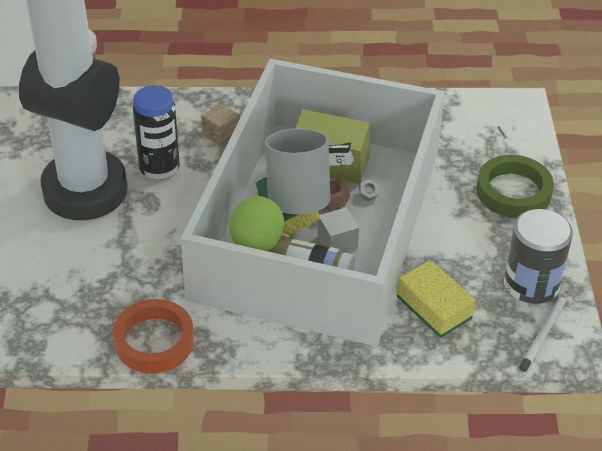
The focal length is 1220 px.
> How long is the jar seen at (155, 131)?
0.14m
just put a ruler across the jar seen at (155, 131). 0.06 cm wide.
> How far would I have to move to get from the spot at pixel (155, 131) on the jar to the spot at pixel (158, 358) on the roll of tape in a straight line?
0.35m
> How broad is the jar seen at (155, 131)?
I think there's been a mix-up: it looks like 0.06m, not 0.06 cm.
